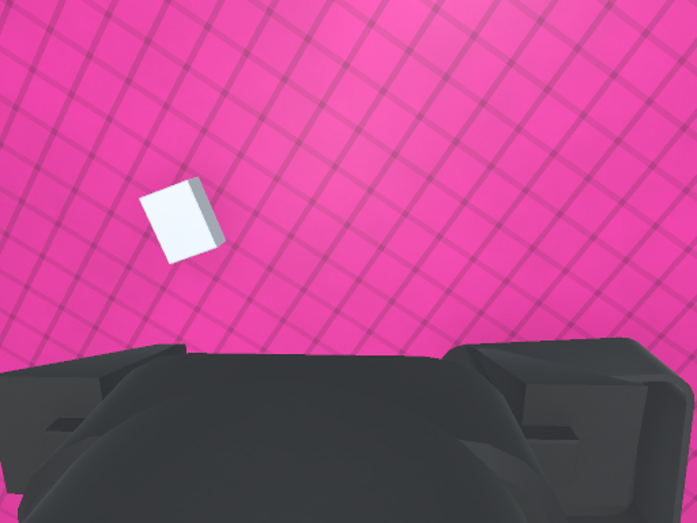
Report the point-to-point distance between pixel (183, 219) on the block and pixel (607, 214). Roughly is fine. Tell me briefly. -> That's roughly 19 centimetres.
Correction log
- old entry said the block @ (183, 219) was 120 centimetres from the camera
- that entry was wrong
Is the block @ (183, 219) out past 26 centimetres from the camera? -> no
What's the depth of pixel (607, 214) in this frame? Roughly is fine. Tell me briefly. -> 22 centimetres.
